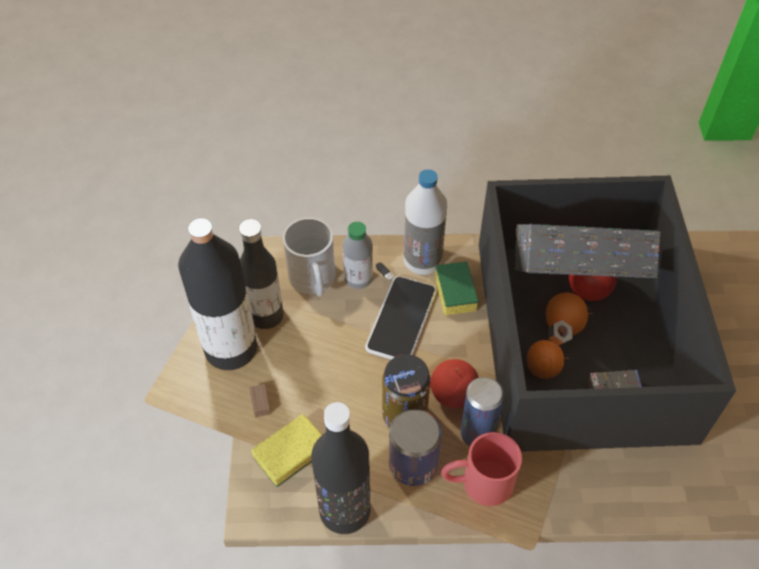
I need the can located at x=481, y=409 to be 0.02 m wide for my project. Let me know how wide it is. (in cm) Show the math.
Distance from the camera ≈ 130.1 cm
Endpoints: (463, 409), (499, 415)
Size in pixels = √((499 − 463)² + (415 − 409)²) = 36 px
Focal length ≈ 910 px
True size = distance from the camera × size in pixels / focal length = 130.1 × 36 / 910 = 5.1 cm
